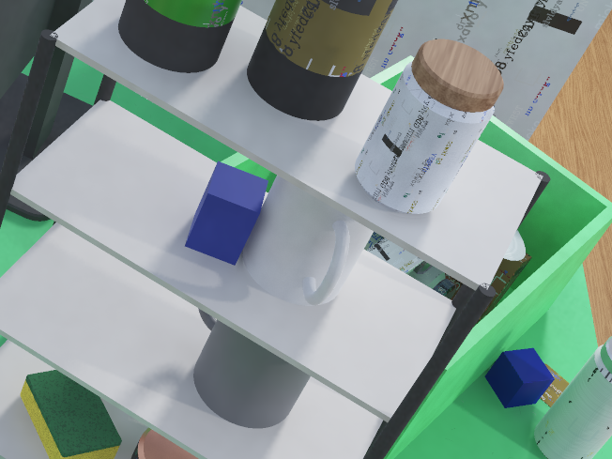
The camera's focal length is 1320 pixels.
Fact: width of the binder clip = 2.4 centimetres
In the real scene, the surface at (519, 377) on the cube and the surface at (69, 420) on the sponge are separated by 51 centimetres, point to point.
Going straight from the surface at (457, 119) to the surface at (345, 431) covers 39 centimetres.
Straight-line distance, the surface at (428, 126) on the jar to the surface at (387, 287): 25 centimetres.
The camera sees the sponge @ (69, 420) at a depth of 117 centimetres.
